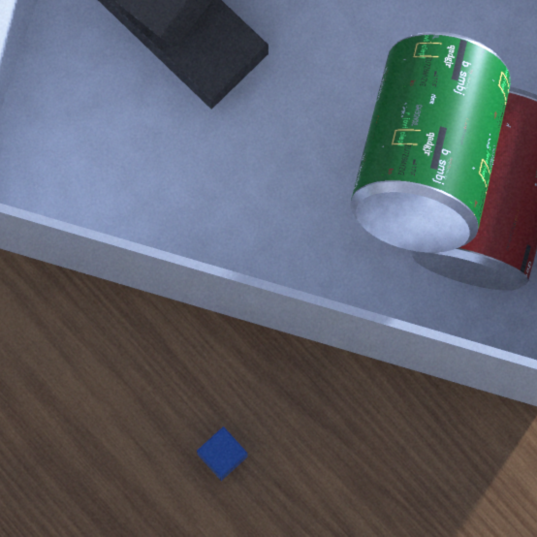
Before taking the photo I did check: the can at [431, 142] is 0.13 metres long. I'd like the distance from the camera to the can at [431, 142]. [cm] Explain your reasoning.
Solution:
Physical size = 13.0 cm (as stated)
Edge pixels: (406, 248), (459, 35)
Size in the image = sqrt((459 - 406)^2 + (248 - 35)^2) = 219 px
Focal length ≈ 2340 px
Depth = focal length * physical size / size in the image = 2340 * 13.0 / 219 = 138.9 cm
